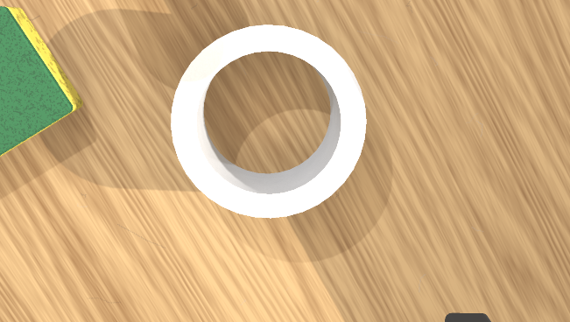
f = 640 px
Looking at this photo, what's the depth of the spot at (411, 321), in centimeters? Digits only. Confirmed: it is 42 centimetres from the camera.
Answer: 42
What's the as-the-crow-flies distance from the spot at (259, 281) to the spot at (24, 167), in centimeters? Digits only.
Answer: 16.1
